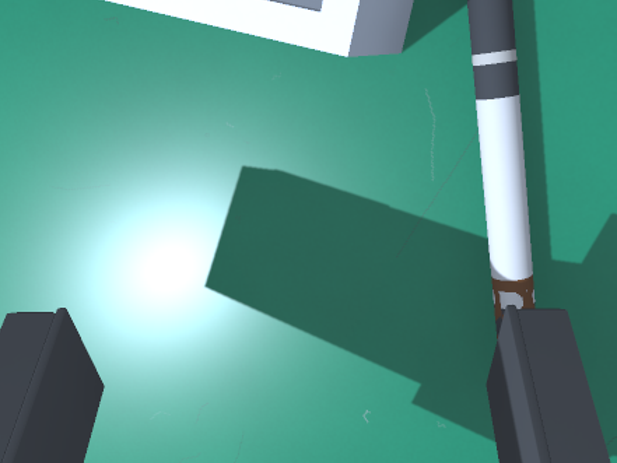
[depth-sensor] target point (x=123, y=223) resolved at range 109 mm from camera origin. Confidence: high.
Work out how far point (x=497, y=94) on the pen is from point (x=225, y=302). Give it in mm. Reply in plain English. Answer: Straight line: 52 mm.
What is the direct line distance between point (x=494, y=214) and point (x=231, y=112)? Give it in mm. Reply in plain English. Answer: I get 40 mm.
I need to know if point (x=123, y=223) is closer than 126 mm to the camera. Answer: Yes
